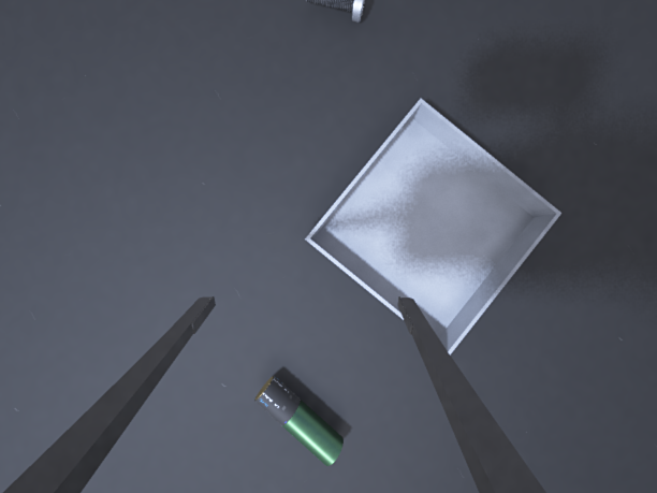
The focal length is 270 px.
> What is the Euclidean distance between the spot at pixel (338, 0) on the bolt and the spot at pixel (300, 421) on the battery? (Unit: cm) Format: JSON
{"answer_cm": 31.4}
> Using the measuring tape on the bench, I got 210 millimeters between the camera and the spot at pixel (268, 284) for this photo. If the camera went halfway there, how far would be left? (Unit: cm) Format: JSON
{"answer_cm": 10.5}
